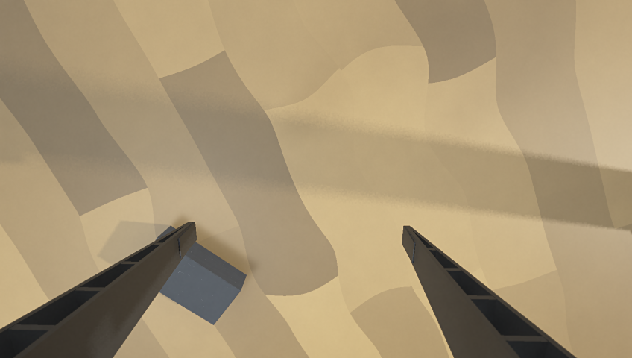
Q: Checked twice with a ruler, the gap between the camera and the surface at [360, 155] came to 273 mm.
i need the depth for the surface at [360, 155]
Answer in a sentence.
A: The answer is 273 mm.
